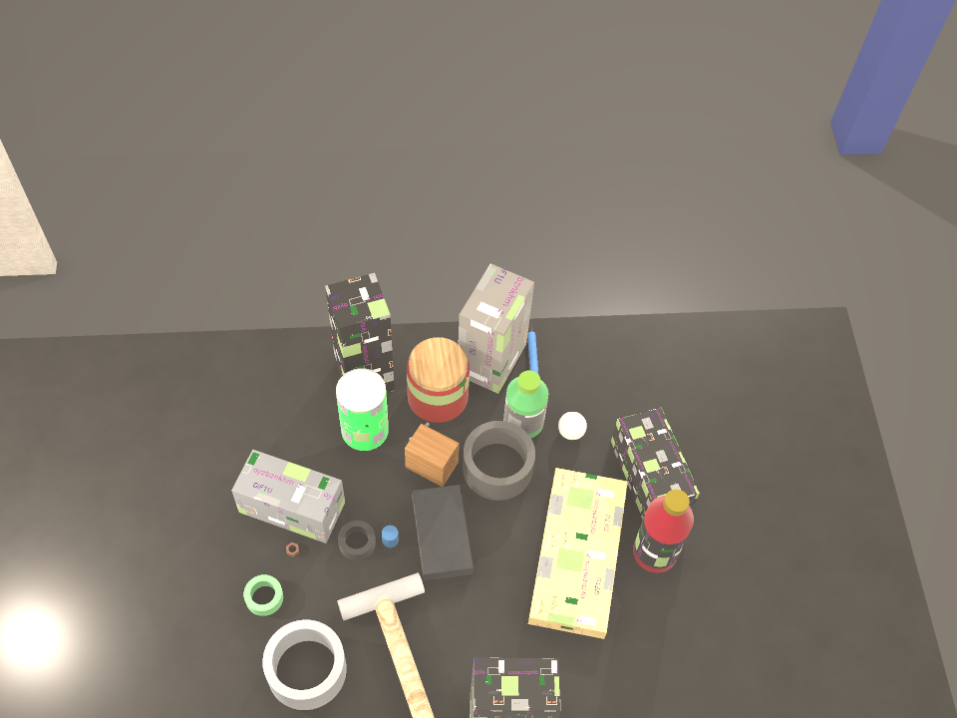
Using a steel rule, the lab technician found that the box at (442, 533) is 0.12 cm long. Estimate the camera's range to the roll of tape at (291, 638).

The roll of tape at (291, 638) sits about 1.49 metres away.

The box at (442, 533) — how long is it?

About 0.12 metres, going by the photo. Is 0.12 cm a typo?

